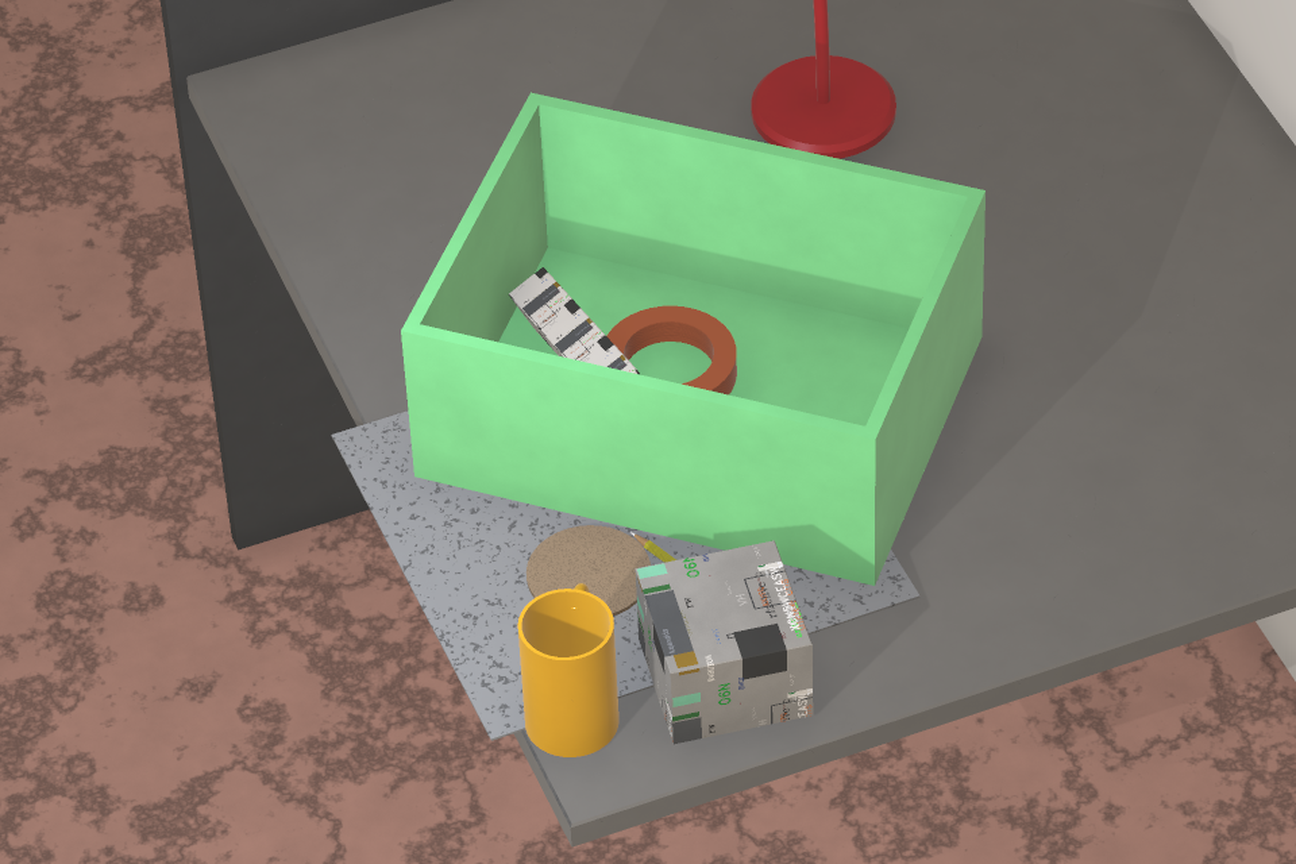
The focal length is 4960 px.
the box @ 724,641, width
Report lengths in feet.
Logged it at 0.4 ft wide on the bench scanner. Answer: 0.4 ft
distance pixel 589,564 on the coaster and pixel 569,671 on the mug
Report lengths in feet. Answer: 0.7 ft
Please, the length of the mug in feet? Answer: 0.4 ft
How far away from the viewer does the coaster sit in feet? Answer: 12 ft
